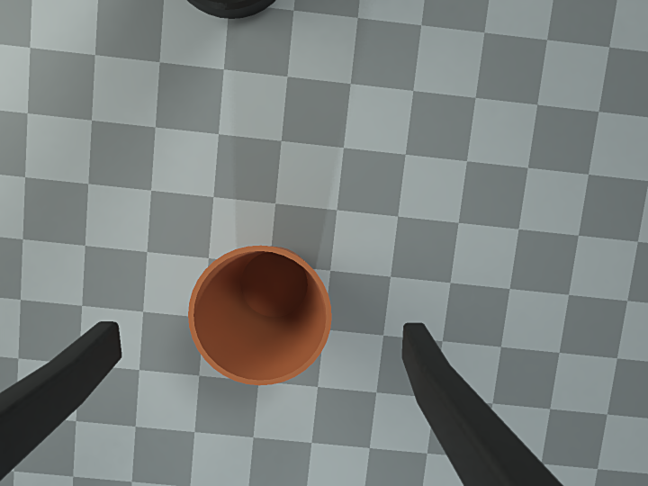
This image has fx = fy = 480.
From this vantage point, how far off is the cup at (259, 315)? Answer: 0.351 m
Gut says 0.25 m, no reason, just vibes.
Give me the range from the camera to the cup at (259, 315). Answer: 0.351 m
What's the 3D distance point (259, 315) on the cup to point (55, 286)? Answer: 0.152 m
